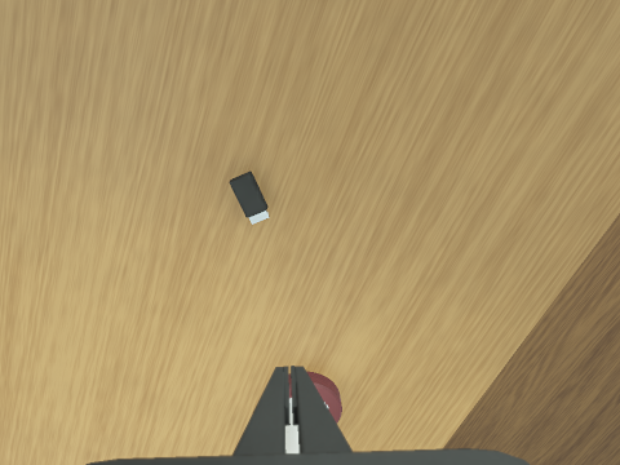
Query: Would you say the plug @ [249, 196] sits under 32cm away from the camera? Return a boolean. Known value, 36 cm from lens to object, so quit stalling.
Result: False
